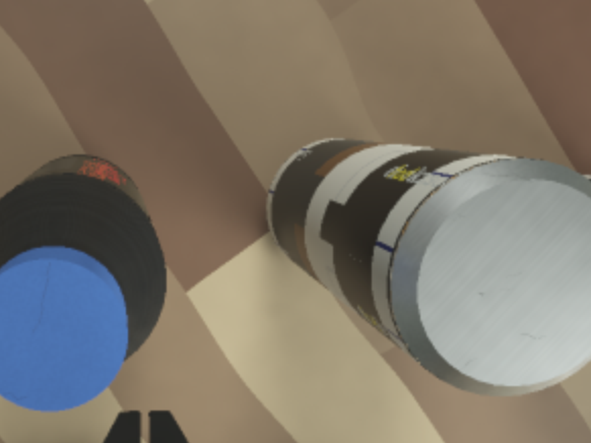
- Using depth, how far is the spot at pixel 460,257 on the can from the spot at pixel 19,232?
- Roughly 0.094 m
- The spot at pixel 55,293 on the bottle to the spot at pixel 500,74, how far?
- Roughly 0.225 m
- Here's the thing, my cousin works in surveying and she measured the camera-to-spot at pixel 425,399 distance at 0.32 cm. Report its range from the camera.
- It looks closer to 0.319 m, so I'd double-check that 0.32 cm.
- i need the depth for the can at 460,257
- Roughly 0.164 m
